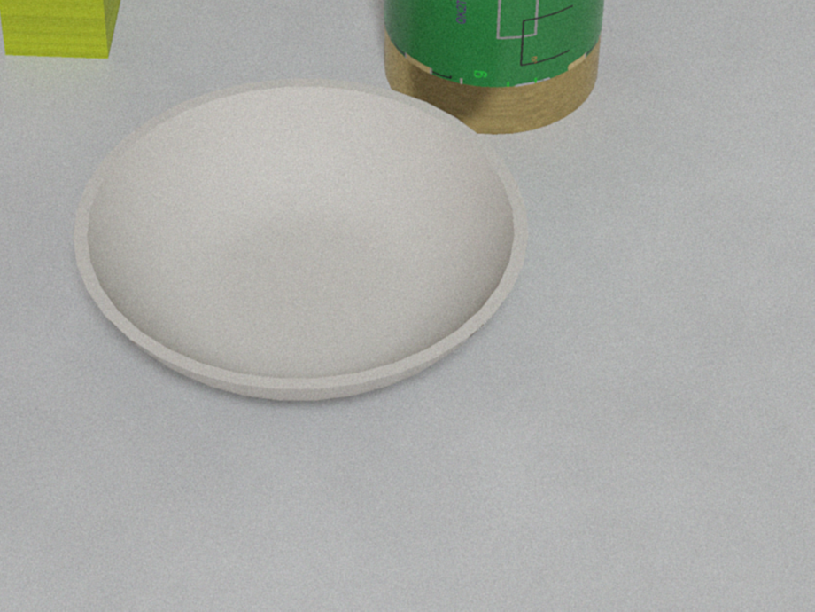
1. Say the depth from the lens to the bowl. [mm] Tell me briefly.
Roughly 559 mm.
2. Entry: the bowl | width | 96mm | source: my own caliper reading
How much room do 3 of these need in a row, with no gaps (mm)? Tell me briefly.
That would be 288 mm.
